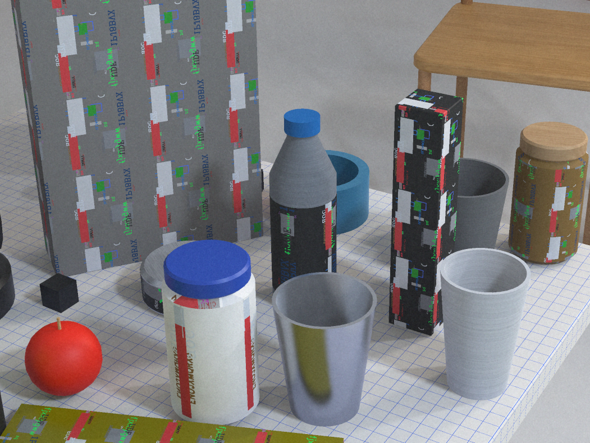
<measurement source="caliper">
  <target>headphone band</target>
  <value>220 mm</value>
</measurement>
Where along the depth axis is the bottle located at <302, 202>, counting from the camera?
931 mm
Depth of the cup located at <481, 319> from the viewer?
828 mm
